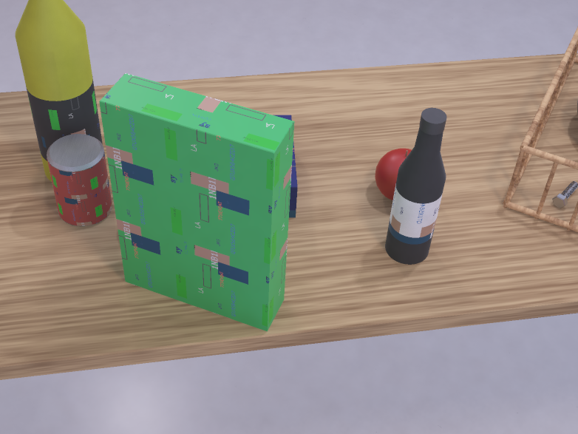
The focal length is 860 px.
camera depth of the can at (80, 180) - 1119 mm
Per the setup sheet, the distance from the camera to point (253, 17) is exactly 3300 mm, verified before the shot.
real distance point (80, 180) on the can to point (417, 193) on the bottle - 445 mm
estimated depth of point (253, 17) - 3300 mm
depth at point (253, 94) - 1443 mm
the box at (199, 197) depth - 974 mm
